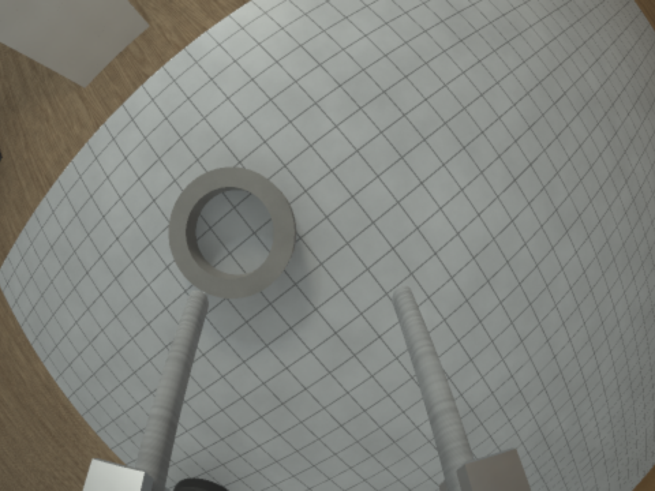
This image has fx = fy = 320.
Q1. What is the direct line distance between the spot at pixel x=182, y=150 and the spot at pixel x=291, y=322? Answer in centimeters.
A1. About 19 cm.

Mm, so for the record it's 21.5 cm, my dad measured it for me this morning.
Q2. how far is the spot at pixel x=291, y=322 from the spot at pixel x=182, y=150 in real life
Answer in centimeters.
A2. 21.5 cm.

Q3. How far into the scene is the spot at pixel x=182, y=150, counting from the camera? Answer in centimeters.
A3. About 30.2 cm.

